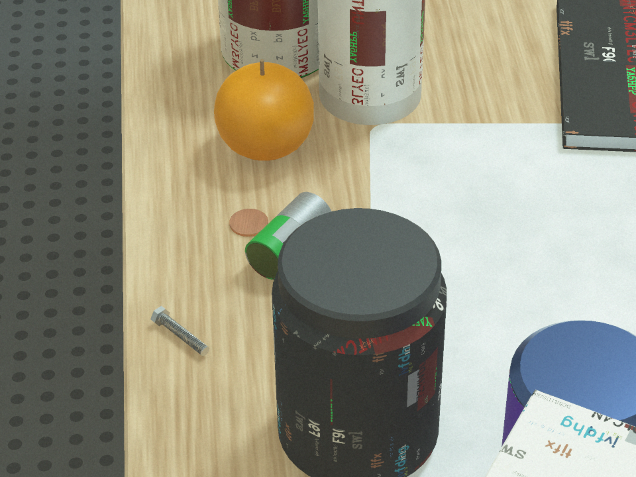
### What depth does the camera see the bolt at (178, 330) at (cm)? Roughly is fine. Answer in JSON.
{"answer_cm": 84}

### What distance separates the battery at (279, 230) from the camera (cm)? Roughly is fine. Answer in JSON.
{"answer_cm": 87}

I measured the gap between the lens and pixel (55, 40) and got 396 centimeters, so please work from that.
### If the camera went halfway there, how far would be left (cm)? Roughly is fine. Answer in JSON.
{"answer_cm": 198}

